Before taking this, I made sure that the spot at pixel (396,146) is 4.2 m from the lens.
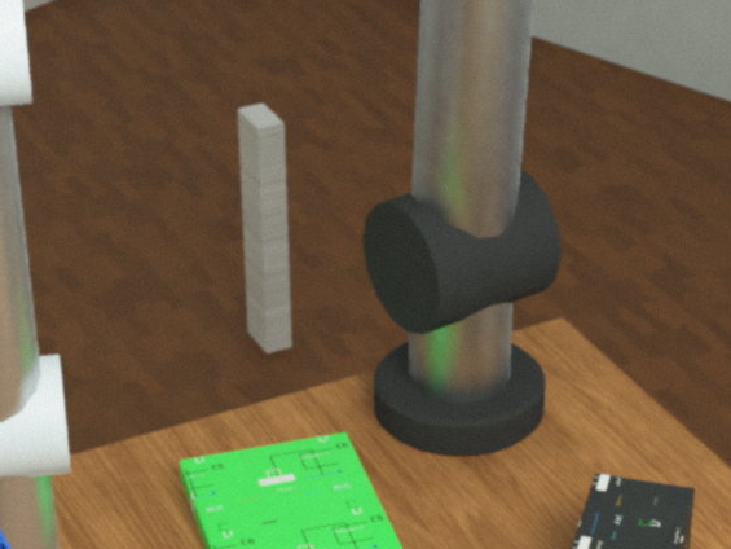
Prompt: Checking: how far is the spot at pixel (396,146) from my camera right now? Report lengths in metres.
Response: 4.2

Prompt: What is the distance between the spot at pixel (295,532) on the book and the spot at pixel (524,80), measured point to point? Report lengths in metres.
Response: 0.4

